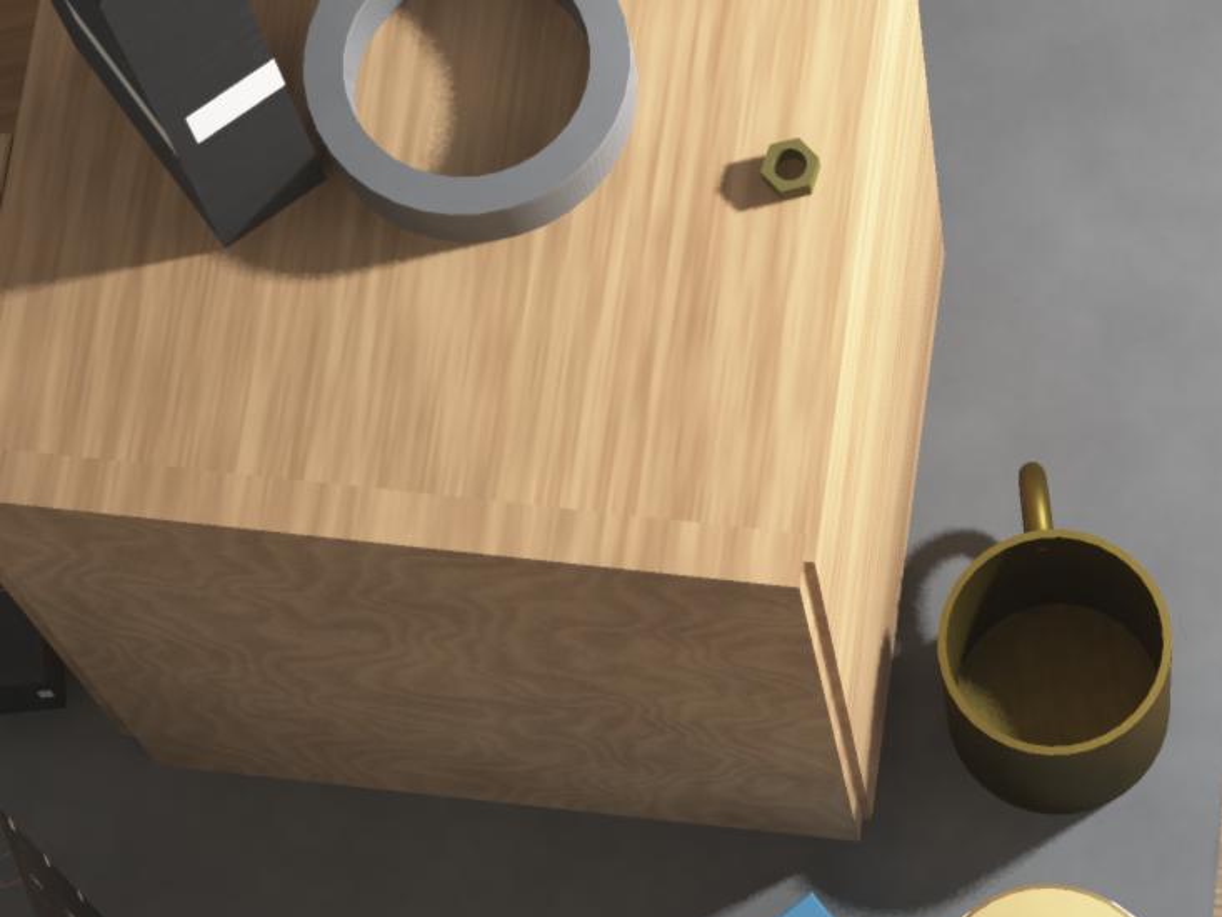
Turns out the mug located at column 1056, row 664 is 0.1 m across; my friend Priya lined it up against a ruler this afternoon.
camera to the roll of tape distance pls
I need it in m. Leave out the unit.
1.62
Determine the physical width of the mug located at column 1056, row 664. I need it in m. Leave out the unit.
0.1
